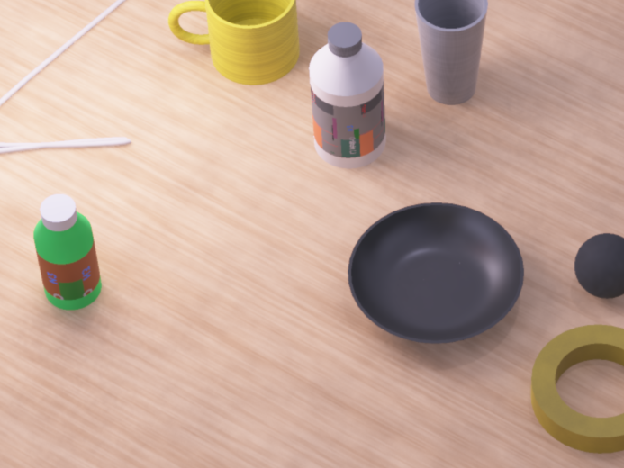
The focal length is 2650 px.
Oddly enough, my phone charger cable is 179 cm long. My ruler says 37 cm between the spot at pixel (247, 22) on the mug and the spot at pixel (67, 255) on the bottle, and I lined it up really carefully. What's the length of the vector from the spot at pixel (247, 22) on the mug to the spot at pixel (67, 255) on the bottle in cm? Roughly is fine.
37 cm
